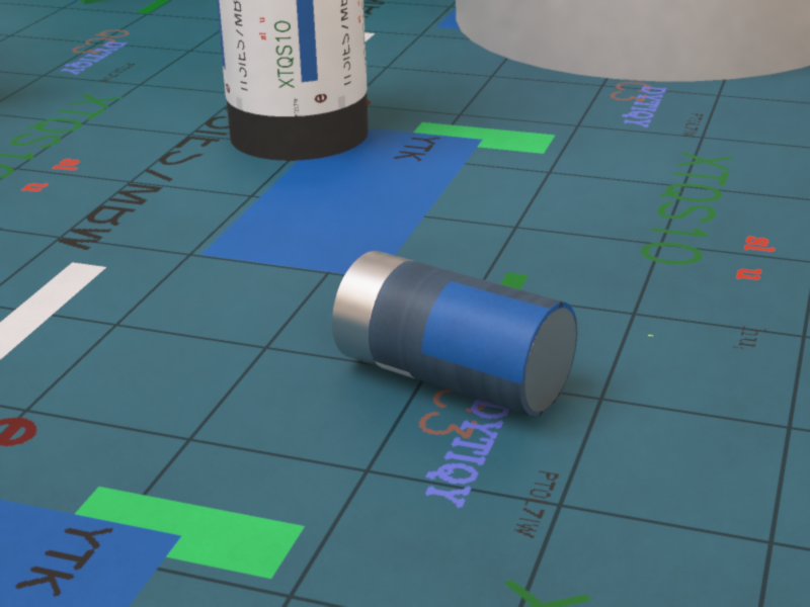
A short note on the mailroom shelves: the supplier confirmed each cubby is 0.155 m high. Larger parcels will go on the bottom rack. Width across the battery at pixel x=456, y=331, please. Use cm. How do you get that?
Distance ≈ 30.2 cm
Opposite edges: (438, 386), (469, 276)
Apparent size = √((469 − 438)² + (386 − 276)²) = 114 px
Focal length ≈ 1360 px
True size = distance × apparent size ÷ focal length = 30.2 × 114 ÷ 1360 = 2.5 cm
